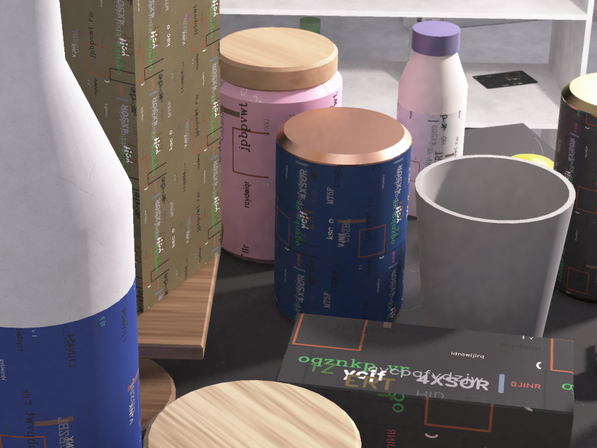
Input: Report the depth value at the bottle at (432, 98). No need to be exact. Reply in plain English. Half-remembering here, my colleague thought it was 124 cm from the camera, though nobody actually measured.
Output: 90 cm from the camera.
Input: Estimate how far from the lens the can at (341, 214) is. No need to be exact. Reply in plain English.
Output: About 77 cm from the camera.
